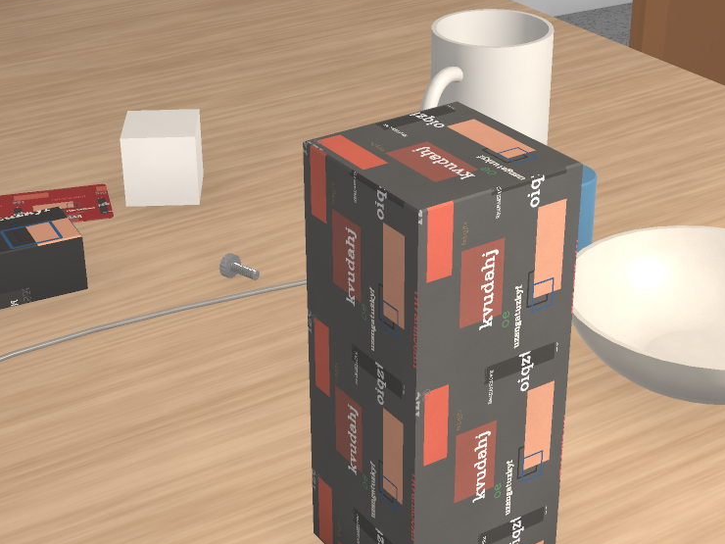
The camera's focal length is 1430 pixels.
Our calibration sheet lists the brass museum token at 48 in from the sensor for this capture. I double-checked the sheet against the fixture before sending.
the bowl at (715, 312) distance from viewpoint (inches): 31.2
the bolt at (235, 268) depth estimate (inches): 33.1
